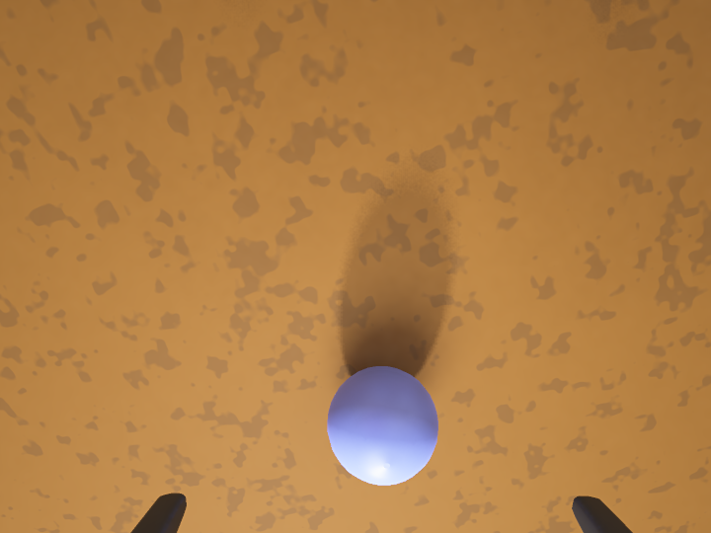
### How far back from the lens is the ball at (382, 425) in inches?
5.5 inches

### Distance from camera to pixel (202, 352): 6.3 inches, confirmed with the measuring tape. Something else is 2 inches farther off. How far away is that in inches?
8.3 inches

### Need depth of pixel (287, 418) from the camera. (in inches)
6.7 inches

